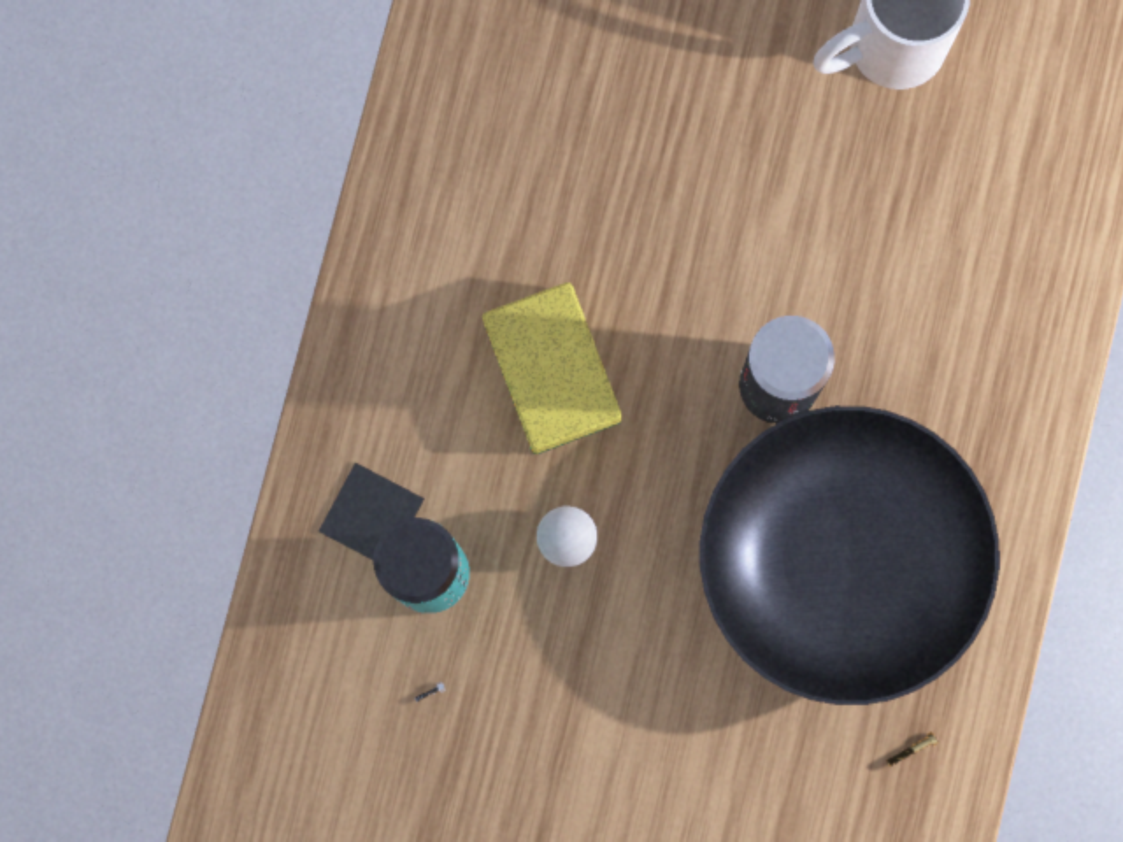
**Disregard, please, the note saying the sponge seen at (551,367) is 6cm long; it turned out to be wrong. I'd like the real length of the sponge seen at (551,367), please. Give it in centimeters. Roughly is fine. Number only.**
10

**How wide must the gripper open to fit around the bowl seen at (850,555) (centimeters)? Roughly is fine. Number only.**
19

